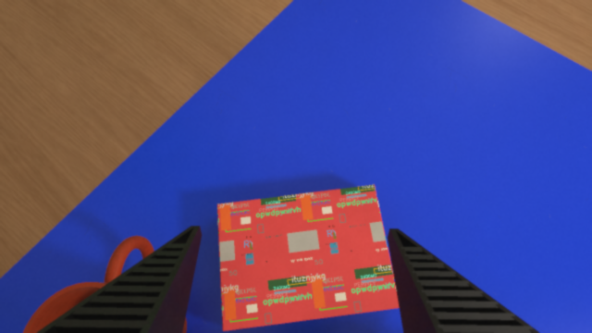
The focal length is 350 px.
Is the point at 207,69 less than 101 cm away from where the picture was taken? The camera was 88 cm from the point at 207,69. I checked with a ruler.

yes

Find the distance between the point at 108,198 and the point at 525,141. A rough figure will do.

33 cm

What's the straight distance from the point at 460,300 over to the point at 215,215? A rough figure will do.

21 cm

